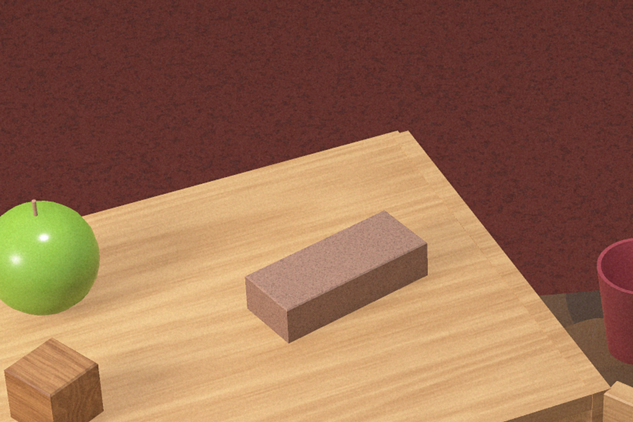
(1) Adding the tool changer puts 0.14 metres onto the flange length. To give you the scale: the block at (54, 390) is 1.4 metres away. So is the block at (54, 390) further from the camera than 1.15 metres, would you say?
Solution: Yes.
